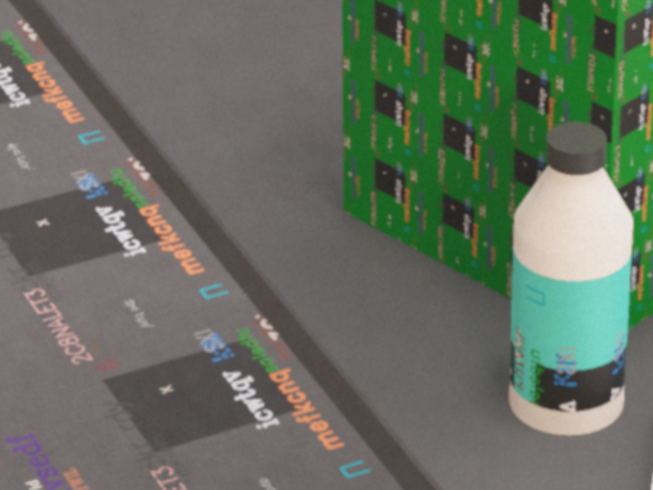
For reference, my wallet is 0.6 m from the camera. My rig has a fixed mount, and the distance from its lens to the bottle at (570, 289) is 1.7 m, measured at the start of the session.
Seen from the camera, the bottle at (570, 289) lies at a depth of 1.7 m.
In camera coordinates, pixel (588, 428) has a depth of 1.8 m.
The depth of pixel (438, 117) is 1.8 m.
